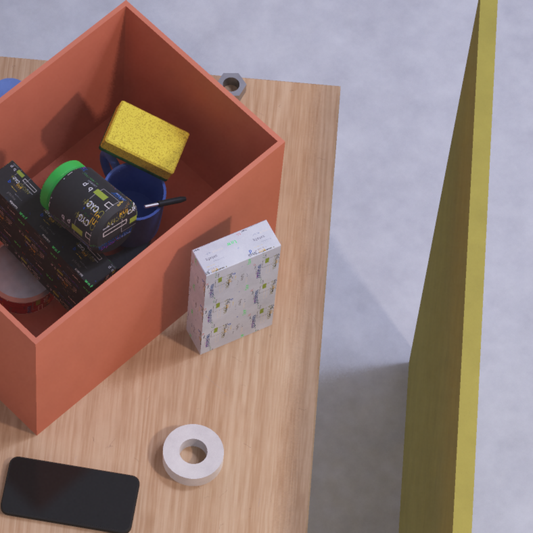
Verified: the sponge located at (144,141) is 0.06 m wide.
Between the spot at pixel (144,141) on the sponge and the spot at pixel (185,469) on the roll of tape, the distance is 0.37 m.
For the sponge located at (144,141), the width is 0.06 m.
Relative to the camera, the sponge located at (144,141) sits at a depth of 3.76 m.
